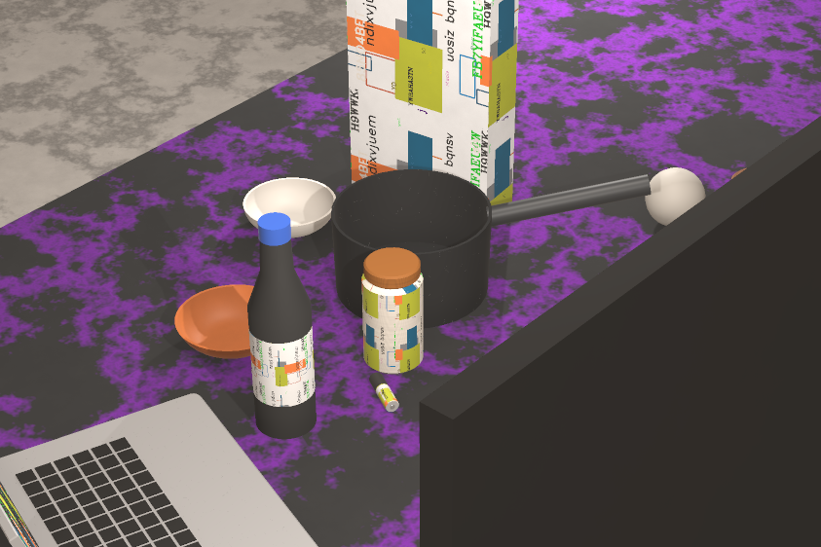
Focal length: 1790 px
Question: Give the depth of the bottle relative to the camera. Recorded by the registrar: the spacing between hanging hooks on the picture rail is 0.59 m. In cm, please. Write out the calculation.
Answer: True span ~ 5.8 cm
Opposite edges: (248, 327), (310, 324)
Span in pixels = sqrt((310 - 248)**2 + (327 - 324)**2) = 62 px
Depth = focal length * true span / span in pixels = 1790 * 5.8 / 62 = 167.5 cm
